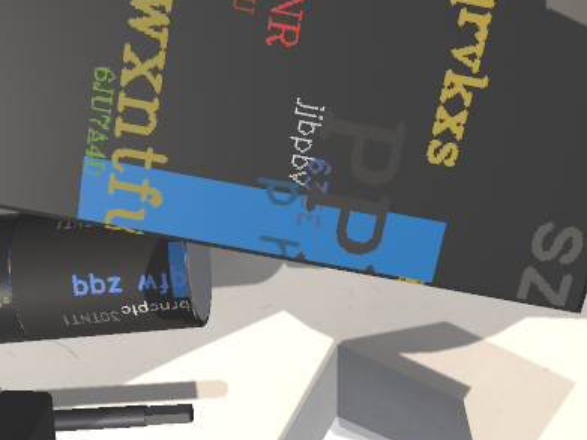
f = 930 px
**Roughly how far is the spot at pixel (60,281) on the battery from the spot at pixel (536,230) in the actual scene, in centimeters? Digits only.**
10.8

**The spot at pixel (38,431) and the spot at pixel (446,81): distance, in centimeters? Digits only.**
8.6

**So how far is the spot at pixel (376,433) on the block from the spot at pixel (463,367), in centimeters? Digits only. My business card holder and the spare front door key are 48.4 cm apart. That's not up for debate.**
3.7

